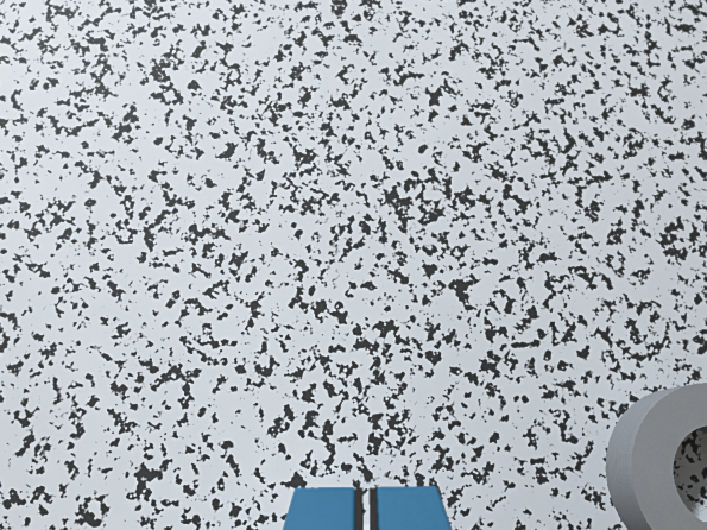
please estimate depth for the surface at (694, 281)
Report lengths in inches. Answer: Approximately 10.5 inches
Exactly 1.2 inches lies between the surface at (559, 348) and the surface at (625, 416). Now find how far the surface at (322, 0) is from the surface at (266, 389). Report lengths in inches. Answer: Approximately 5.9 inches
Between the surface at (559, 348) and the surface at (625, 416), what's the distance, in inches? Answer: 1.2 inches
